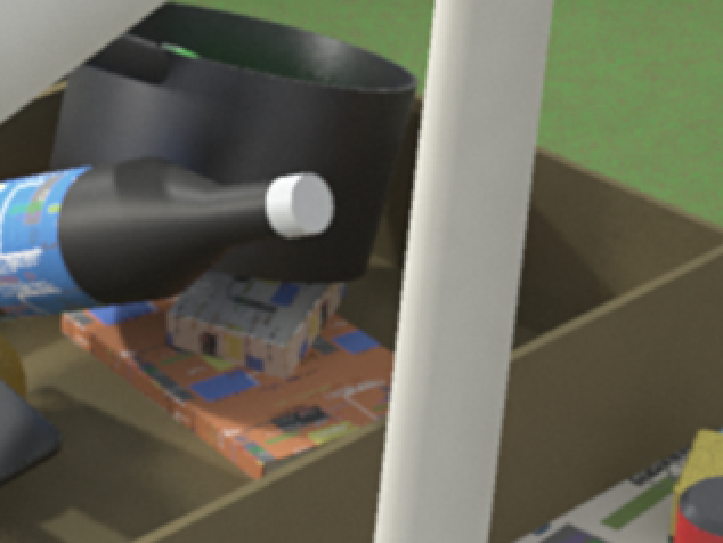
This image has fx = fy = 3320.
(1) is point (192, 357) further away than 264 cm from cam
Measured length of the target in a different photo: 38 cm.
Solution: no
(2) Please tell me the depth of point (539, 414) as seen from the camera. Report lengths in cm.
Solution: 177 cm
